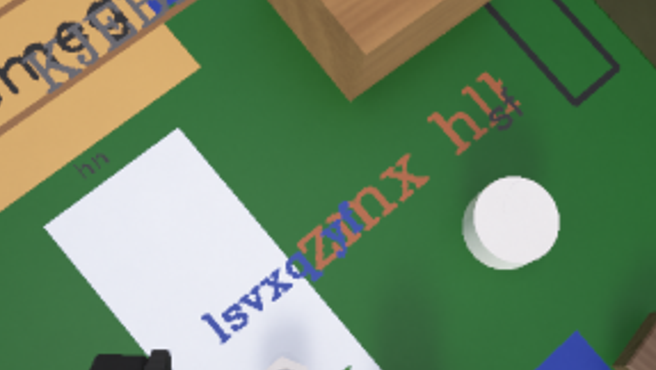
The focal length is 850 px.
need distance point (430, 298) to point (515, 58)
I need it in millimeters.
Going straight from point (430, 298) to point (515, 58) covers 79 mm.
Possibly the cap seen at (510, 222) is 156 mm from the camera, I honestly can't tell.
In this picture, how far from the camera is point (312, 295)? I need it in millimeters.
The z-distance from the camera to point (312, 295) is 237 mm.
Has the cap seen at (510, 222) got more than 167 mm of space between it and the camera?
Yes
